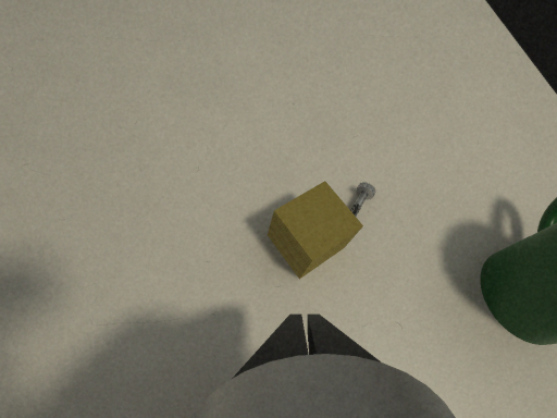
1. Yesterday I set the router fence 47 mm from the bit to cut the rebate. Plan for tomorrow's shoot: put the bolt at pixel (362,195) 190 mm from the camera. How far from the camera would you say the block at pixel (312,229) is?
204 mm
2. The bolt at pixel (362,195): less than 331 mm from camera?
yep
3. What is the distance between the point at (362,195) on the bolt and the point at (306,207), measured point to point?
65 mm
